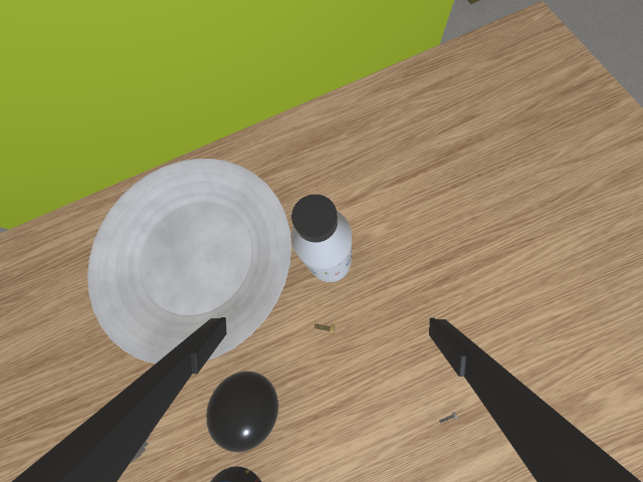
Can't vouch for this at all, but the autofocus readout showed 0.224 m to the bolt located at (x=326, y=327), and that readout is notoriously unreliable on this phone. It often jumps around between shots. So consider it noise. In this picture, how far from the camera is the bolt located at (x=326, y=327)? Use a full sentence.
The z-distance from the camera to the bolt located at (x=326, y=327) is 0.311 m.
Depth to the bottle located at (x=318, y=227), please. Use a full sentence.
The bottle located at (x=318, y=227) sits 0.184 m from the camera.
